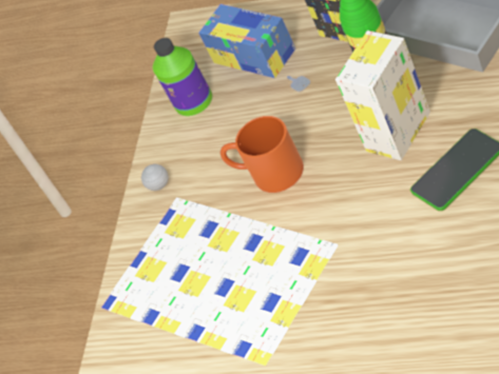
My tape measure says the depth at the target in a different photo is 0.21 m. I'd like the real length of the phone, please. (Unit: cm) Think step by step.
Distance ≈ 200.5 cm
Endpoints: (424, 201), (490, 136)
Apparent size = √((490 − 424)² + (201 − 136)²) = 93 px
Focal length ≈ 1380 px
Physical size = distance × apparent size / focal length = 200.5 × 93 / 1380 = 13.5 cm
